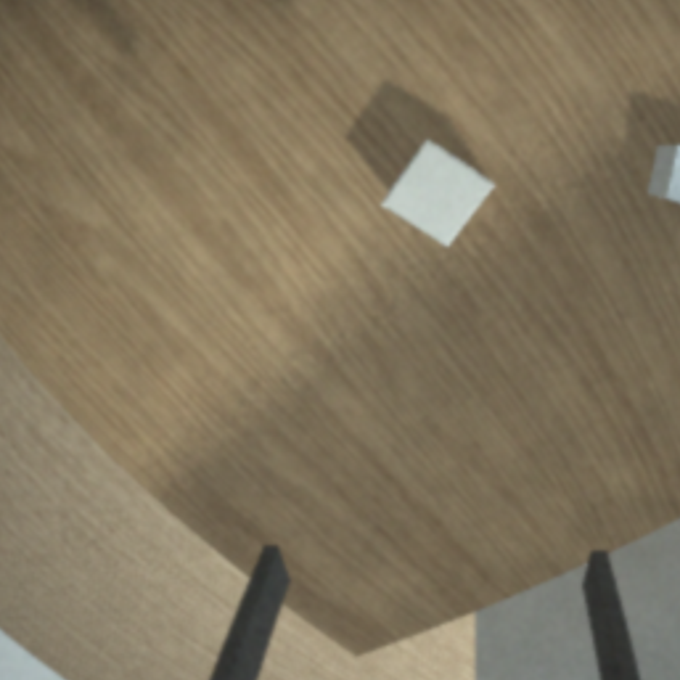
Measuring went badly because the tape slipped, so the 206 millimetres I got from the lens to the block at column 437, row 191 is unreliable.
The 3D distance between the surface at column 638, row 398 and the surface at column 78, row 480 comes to 2088 millimetres.
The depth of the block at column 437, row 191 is 241 millimetres.
